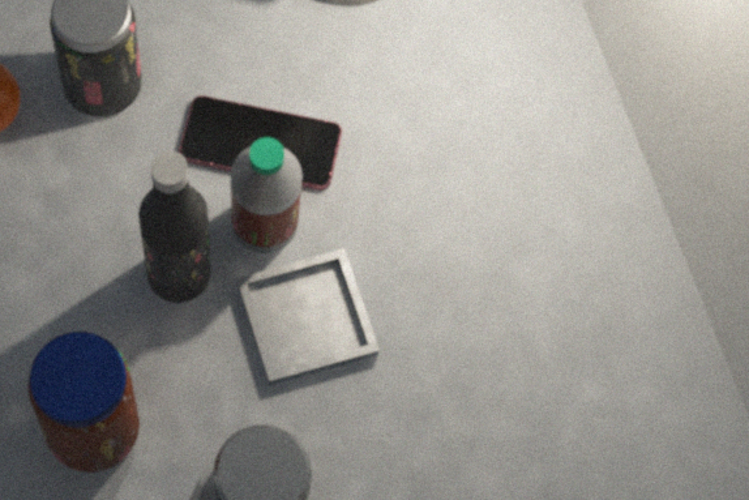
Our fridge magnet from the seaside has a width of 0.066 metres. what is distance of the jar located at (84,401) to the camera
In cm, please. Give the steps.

True size ≈ 8.2 cm
Endpoints: (37, 417), (132, 385)
Apparent size = sqrt((132 - 37)^2 + (417 - 385)^2) = 100 px
Focal length ≈ 1650 px
Depth = focal length * true size / apparent size = 1650 * 8.2 / 100 = 135.3 cm
